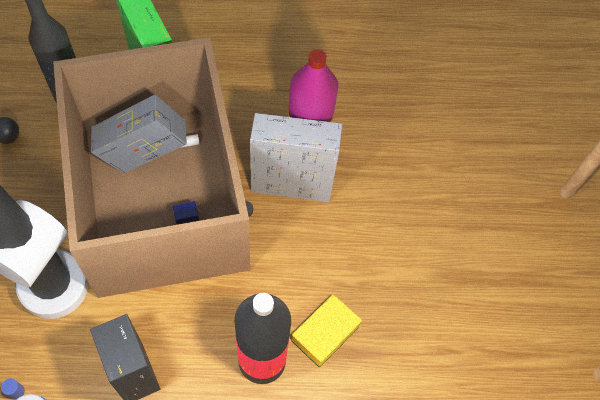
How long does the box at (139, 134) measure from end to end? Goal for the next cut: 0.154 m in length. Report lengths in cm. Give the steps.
Distance from the camera ≈ 137.2 cm
Endpoints: (97, 156), (180, 114)
Span in the image = √((180 − 97)² + (156 − 114)²) = 93 px
Focal length ≈ 690 px
True span = distance from the camera × span in the image / focal length = 137.2 × 93 / 690 = 18.5 cm
